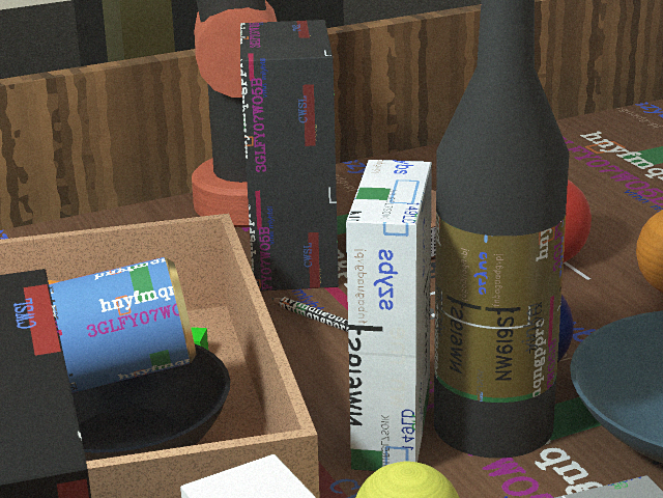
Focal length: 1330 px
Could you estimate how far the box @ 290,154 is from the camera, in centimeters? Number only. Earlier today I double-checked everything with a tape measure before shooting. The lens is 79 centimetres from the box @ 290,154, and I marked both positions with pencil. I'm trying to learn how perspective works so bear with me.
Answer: 79
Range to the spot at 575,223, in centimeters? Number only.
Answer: 82
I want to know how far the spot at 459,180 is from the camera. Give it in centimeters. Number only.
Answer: 60.5
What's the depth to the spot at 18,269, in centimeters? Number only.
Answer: 76.6
